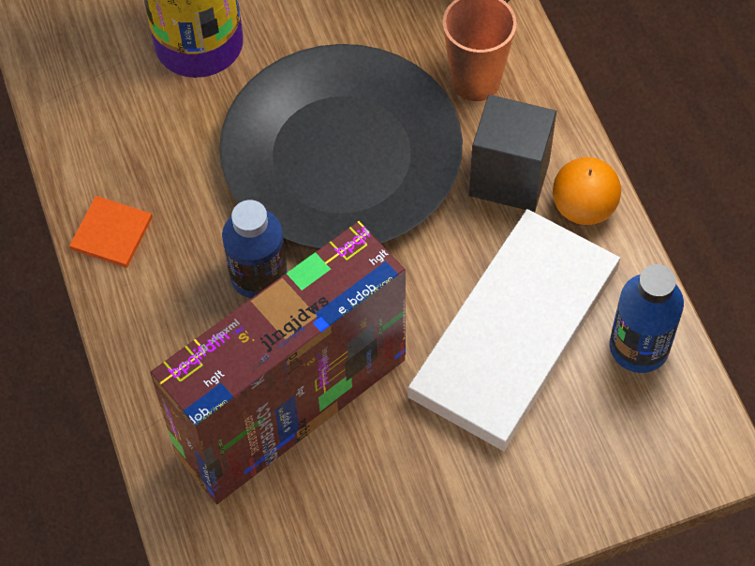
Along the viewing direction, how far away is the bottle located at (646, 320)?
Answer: 1.42 metres.
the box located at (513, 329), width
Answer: 0.1 metres.
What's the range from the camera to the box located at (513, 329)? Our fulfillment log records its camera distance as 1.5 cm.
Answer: It looks closer to 1.5 metres, so I'd double-check that 1.5 cm.
